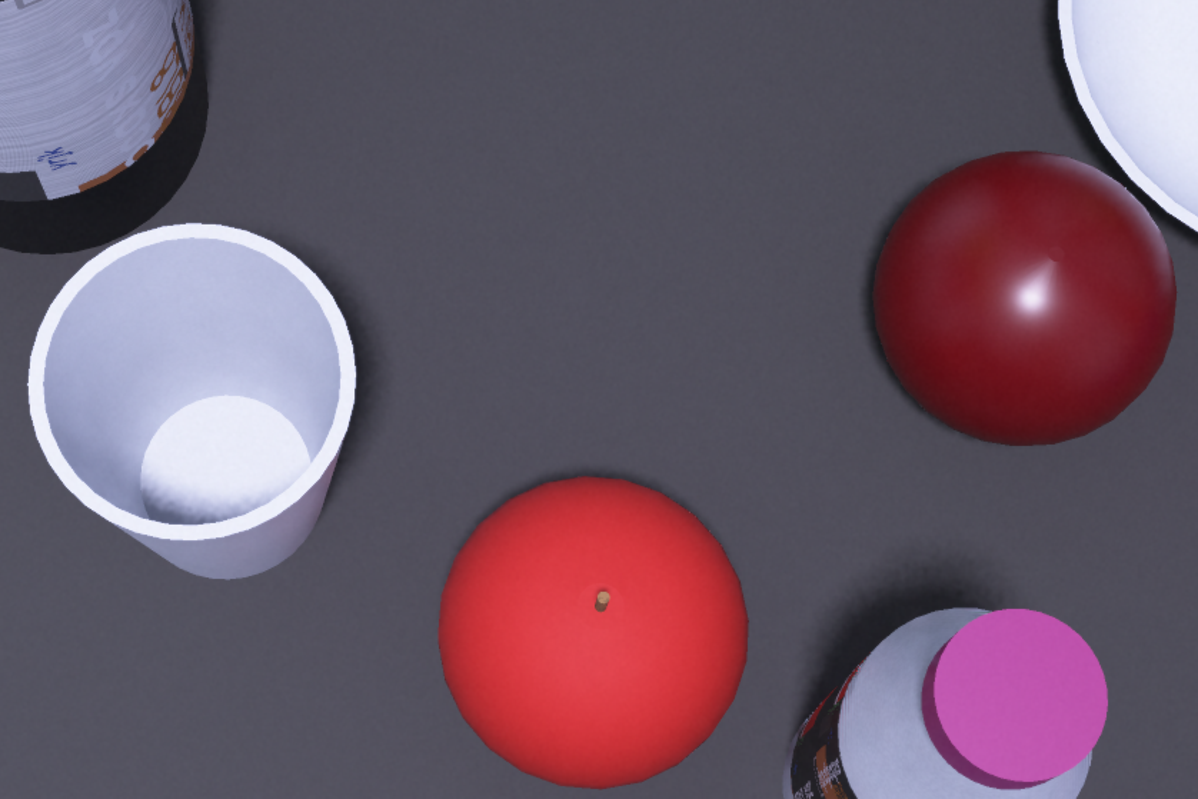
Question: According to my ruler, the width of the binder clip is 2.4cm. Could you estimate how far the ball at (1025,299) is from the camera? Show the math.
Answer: Actual size ≈ 6.5 cm
Opposite edges: (918, 193), (1129, 403)
Size in pixels = √((1129 - 918)² + (403 - 193)²) = 298 px
Focal length ≈ 2660 px
Distance = focal length × actual size / size in pixels = 2660 × 6.5 / 298 = 58.0 cm
